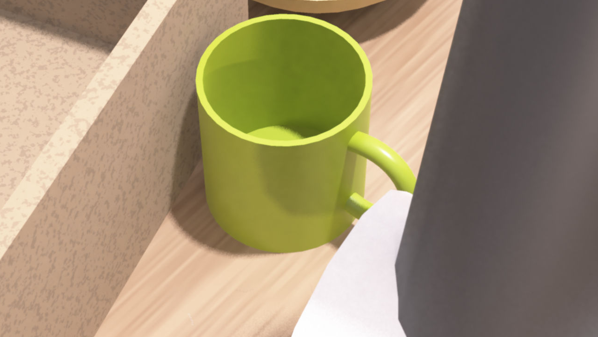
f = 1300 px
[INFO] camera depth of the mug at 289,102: 65.2 cm
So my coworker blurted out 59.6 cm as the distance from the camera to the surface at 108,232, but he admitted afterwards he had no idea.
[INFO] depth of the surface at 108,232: 56.9 cm
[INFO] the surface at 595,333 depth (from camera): 36.1 cm
